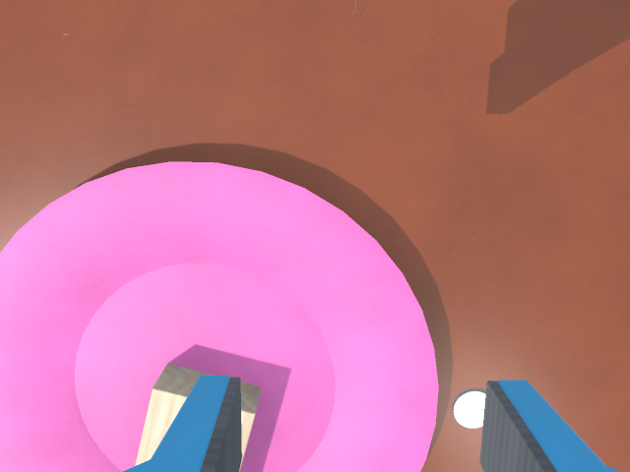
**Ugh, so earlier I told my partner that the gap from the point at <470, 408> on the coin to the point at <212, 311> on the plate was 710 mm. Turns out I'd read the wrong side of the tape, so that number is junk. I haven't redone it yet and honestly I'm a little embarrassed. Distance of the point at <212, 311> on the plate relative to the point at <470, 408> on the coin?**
129 mm

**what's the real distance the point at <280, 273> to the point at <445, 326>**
80 mm

